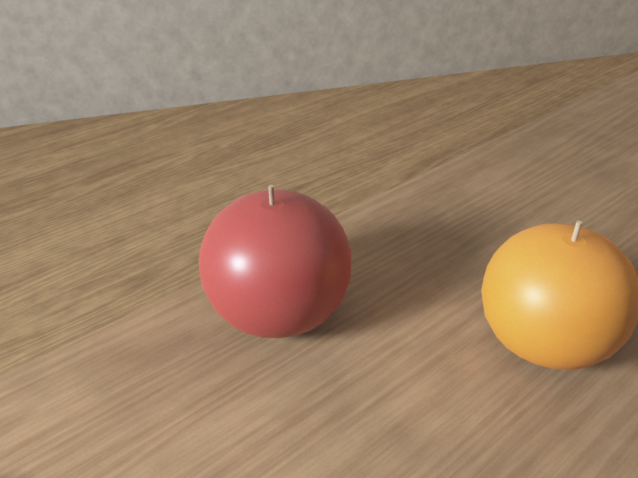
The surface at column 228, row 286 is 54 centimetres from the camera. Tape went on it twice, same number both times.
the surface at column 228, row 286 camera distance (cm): 54
